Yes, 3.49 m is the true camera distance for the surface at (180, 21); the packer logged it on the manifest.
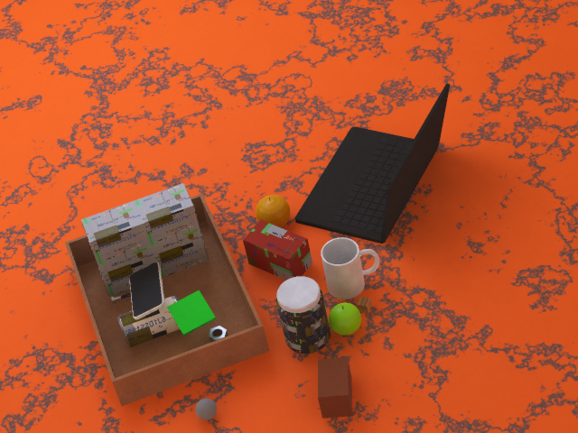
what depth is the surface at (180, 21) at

3.49 m.

